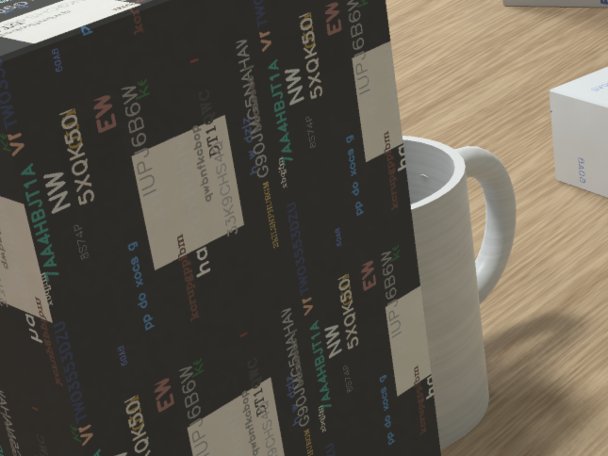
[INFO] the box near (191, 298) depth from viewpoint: 29 centimetres
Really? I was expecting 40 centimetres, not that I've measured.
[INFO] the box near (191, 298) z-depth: 29 centimetres
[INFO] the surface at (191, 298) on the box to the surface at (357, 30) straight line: 6 centimetres
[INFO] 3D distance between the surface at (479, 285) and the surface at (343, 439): 17 centimetres
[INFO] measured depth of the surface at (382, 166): 32 centimetres
